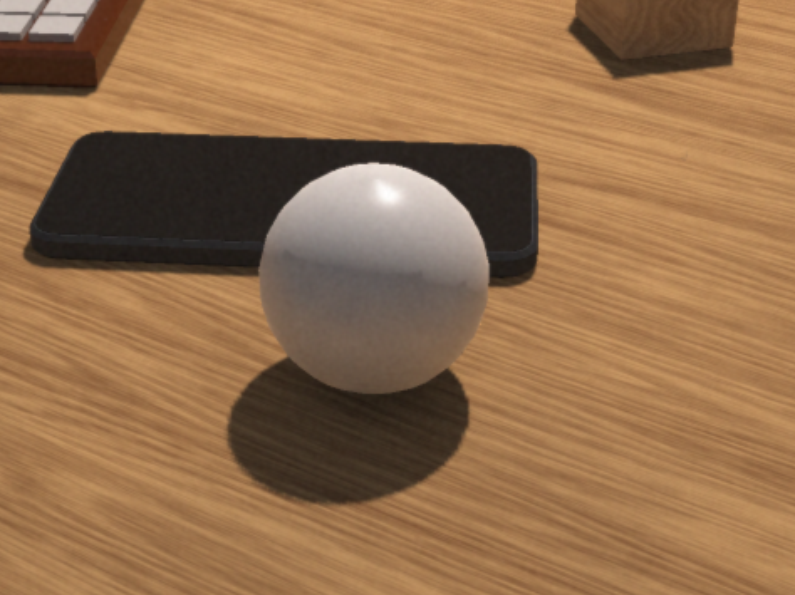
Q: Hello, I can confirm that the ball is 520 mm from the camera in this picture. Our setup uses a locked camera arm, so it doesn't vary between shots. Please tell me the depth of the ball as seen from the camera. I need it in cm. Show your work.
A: Distance from the camera: about 52.0 cm (as stated)
Answer: 52.0 cm
